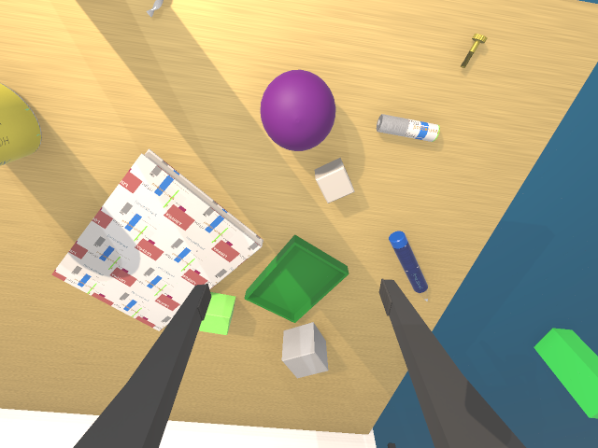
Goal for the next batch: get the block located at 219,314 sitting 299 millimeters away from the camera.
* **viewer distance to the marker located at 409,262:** 298 millimeters.
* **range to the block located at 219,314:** 325 millimeters.
